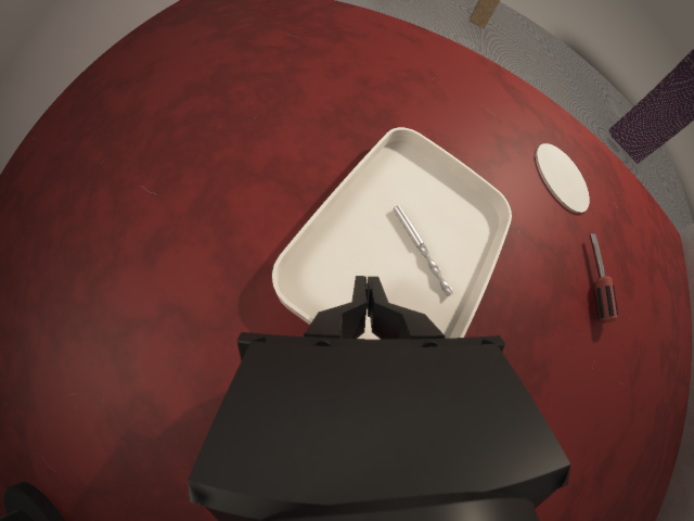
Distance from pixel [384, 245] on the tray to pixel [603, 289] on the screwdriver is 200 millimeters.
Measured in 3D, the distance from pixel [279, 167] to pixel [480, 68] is 281 millimeters.
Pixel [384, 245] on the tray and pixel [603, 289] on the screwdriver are 200 millimeters apart.
